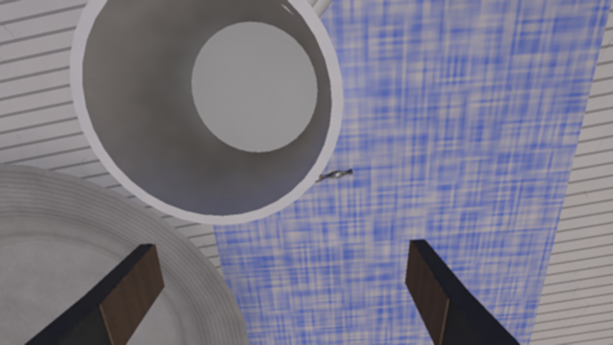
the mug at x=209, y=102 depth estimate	15cm
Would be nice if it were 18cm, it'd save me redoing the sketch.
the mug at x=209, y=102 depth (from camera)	15cm
